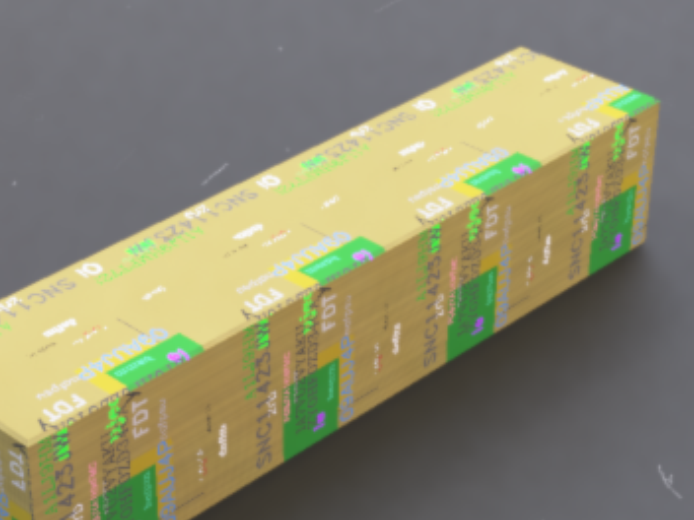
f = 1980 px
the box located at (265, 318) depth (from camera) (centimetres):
38.1
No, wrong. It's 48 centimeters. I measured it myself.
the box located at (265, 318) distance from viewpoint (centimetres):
48
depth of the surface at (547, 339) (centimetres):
56
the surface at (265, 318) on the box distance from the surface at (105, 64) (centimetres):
25.2
